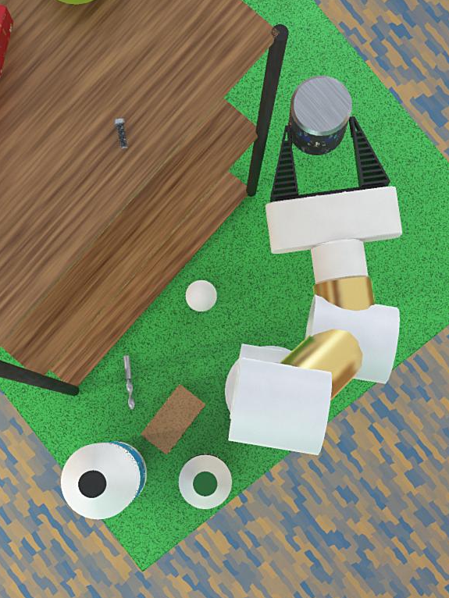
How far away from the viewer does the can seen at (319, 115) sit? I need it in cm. 134.6
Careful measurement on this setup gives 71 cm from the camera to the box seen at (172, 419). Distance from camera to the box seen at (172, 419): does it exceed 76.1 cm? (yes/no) No
